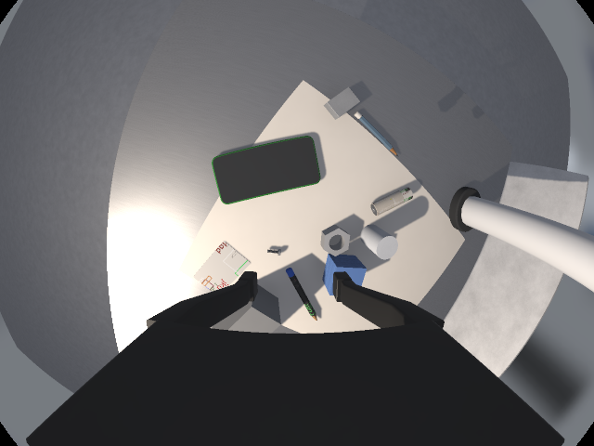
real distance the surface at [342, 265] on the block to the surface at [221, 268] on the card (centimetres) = 18.4
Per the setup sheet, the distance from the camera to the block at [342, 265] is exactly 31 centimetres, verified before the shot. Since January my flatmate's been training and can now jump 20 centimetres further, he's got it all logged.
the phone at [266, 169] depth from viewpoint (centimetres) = 29.1
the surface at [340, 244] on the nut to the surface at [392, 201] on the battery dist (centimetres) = 10.5
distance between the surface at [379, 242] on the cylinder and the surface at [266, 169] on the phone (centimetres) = 18.1
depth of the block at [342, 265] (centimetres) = 31
